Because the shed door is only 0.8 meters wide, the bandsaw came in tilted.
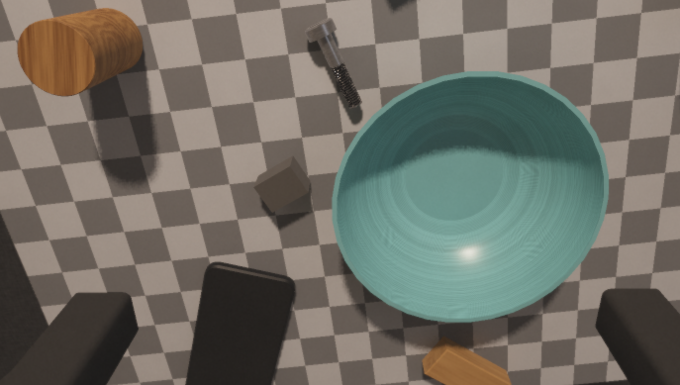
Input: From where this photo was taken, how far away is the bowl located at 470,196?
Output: 0.382 meters
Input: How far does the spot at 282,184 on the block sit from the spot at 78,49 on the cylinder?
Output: 0.143 meters
